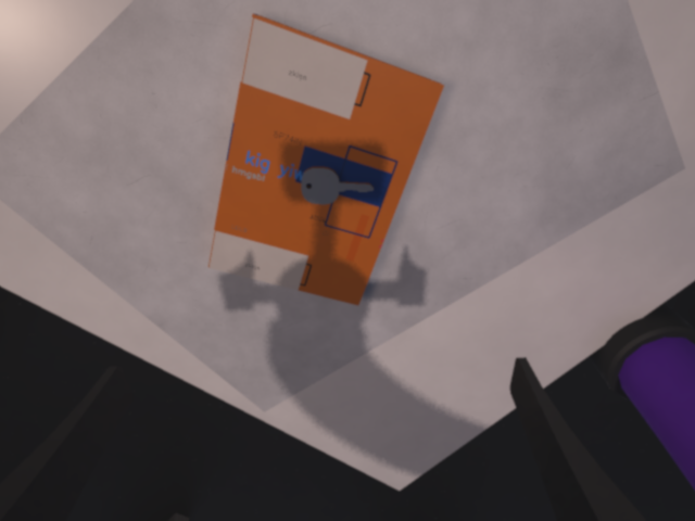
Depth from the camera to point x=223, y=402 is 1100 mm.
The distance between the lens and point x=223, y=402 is 1100 mm.
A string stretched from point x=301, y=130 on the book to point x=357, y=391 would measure 209 mm.
